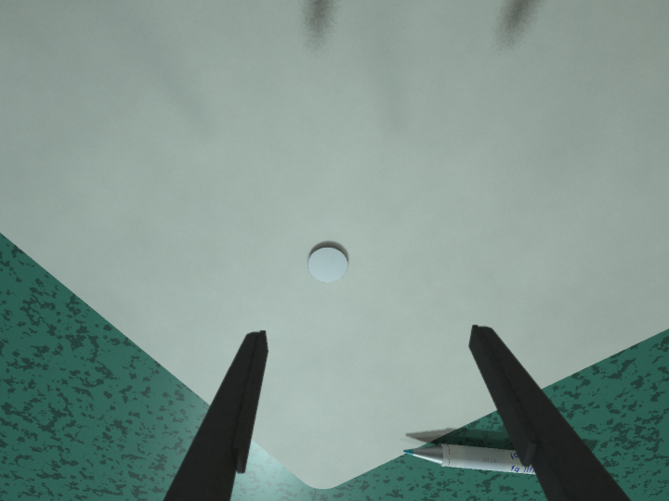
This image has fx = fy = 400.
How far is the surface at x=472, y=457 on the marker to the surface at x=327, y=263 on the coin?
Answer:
About 0.152 m
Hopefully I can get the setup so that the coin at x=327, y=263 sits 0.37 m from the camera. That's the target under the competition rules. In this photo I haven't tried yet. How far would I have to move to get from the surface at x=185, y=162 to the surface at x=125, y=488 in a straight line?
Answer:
About 0.233 m
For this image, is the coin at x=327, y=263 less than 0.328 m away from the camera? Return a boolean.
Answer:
True
